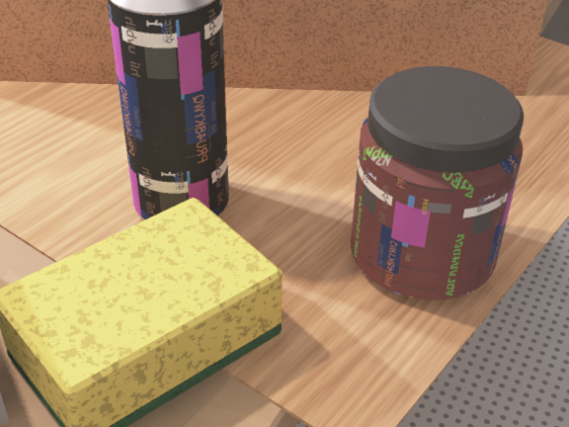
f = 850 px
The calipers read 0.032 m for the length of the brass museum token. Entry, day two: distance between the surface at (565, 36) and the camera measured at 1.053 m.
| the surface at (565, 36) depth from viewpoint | 1.053 m |
